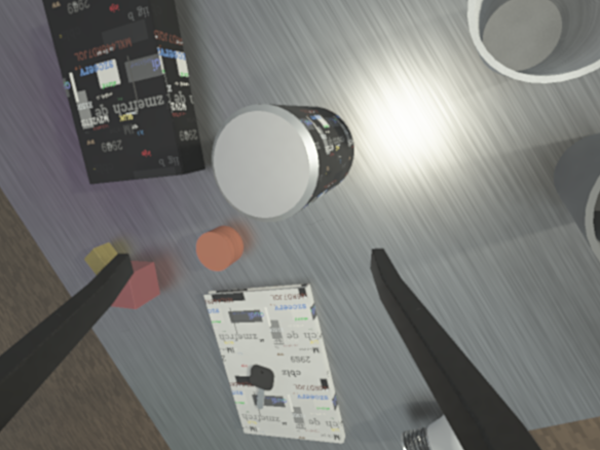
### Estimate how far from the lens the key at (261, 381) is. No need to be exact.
Depth: 41 cm.

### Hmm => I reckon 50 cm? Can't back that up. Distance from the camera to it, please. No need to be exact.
Looks like 41 cm.

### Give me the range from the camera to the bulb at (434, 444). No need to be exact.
It's about 33 cm away.

